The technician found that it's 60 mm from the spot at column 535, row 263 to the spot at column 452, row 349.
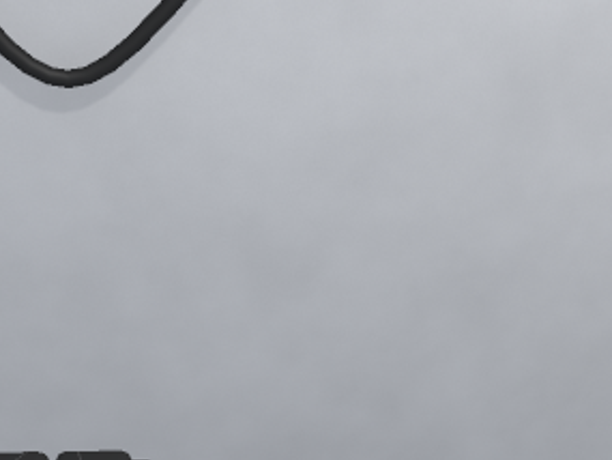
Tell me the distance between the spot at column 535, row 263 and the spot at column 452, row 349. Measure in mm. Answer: 60
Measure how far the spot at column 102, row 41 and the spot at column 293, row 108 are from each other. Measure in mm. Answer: 84
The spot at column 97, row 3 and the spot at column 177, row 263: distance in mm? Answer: 120
